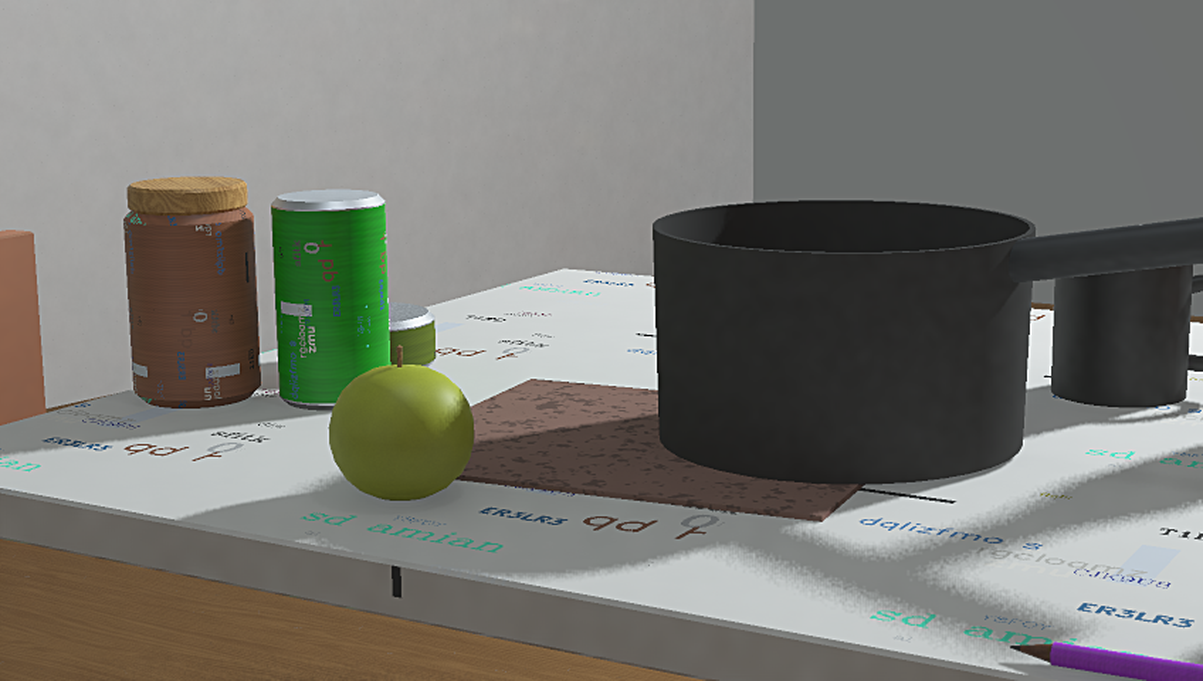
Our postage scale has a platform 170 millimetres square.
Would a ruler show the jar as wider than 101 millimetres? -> no
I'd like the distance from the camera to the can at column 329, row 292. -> I'd say 1111 millimetres.
